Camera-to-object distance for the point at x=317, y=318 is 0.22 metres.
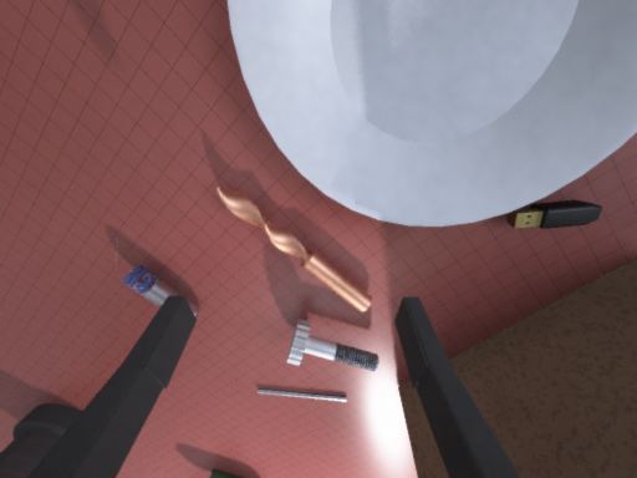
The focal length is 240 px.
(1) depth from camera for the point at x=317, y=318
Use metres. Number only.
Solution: 0.22
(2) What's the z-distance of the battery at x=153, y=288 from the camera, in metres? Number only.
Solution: 0.203
